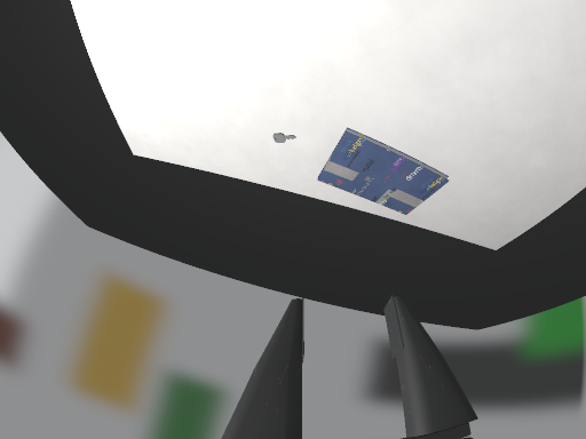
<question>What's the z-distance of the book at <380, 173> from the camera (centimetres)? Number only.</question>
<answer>42.3</answer>
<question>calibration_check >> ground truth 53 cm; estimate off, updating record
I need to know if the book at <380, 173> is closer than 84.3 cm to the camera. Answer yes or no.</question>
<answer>yes</answer>
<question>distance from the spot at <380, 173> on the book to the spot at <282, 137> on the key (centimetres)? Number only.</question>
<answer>21.4</answer>
